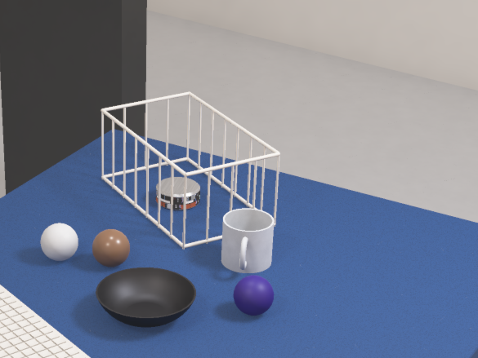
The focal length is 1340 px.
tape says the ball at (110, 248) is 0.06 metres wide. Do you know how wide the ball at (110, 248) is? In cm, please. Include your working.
Actual size = 6.0 cm (given)
There's nothing to calculate: the width is 6.0 cm.
